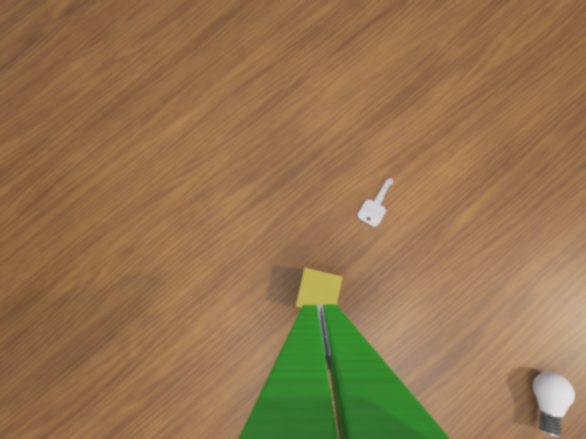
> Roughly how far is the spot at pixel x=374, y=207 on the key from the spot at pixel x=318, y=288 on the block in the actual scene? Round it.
4 inches
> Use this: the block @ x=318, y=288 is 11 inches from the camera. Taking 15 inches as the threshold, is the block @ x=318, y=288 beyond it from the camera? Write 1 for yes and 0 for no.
0
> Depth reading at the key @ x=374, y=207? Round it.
12 inches
